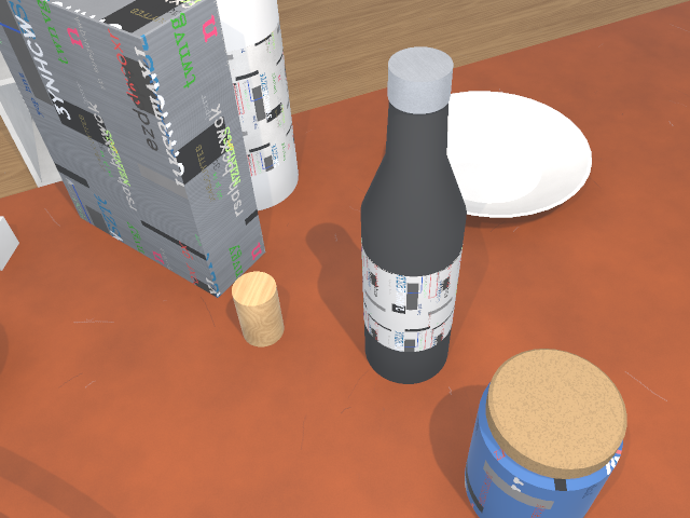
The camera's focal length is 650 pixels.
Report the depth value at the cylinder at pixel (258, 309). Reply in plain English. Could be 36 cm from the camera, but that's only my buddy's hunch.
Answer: The distance from the camera to the cylinder at pixel (258, 309) is 44.4 cm.
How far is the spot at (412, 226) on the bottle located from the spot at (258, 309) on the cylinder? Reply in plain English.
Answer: The straight-line distance between the spot at (412, 226) on the bottle and the spot at (258, 309) on the cylinder is 14.8 cm.
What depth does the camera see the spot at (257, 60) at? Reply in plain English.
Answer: The spot at (257, 60) sits 47.5 cm from the camera.
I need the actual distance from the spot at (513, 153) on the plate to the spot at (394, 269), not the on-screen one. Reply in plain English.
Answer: Measured in 3D, the distance from the spot at (513, 153) on the plate to the spot at (394, 269) is 29.3 cm.
